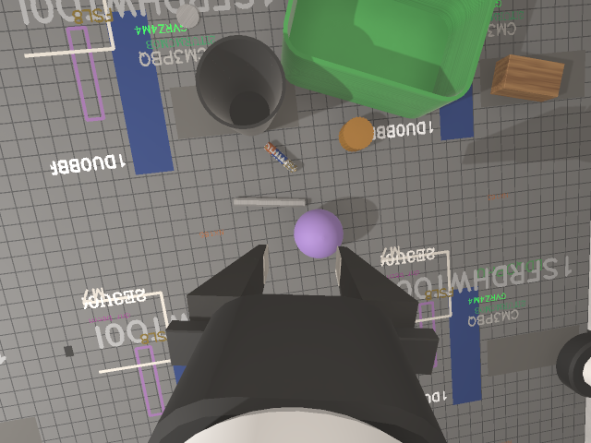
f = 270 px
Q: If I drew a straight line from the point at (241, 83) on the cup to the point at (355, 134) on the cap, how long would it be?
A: 13.7 cm
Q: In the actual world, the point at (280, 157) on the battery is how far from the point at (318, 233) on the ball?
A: 10.2 cm
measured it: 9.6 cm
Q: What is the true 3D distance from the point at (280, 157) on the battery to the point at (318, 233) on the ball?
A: 9.6 cm
